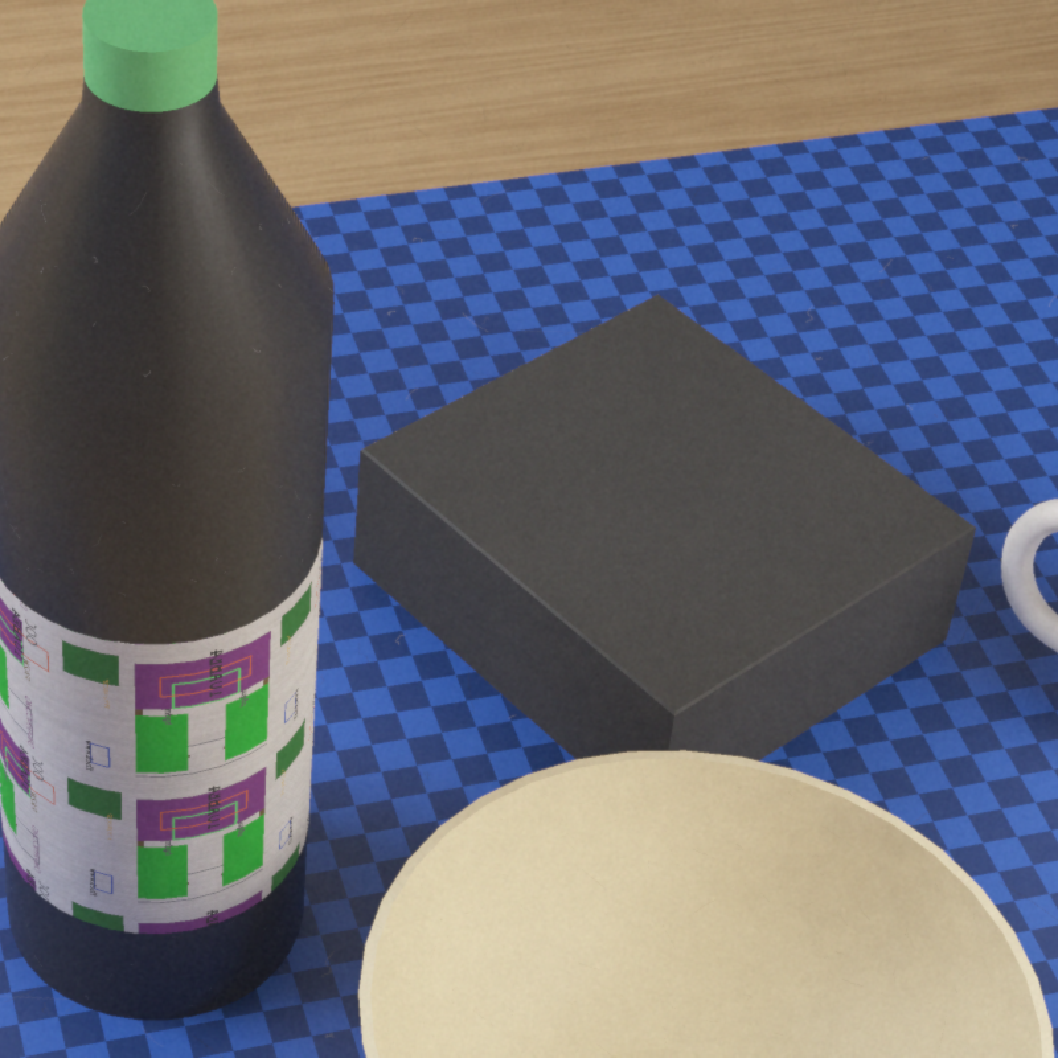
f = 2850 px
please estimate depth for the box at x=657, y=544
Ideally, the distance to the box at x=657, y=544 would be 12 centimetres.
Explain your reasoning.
True size ≈ 15.6 cm
Opposite edges: (482, 385), (844, 704)
Apparent size = sqrt((844 - 482)^2 + (704 - 385)^2) = 482 px
Distance from the camera = focal length * true size / apparent size = 2850 * 15.6 / 482 = 92.2 cm
